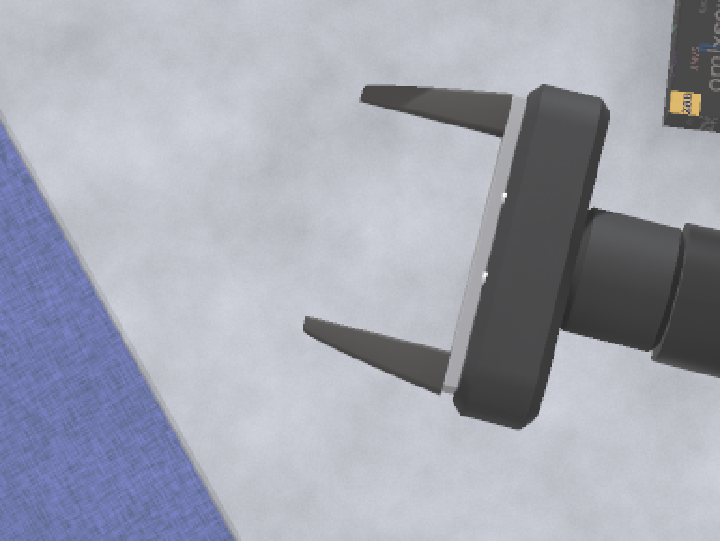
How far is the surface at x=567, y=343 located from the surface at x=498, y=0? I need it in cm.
approx. 16.9 centimeters

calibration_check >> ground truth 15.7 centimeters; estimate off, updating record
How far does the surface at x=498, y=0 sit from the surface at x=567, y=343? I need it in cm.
15.7 centimeters

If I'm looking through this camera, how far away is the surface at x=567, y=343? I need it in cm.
approx. 124.6 centimeters

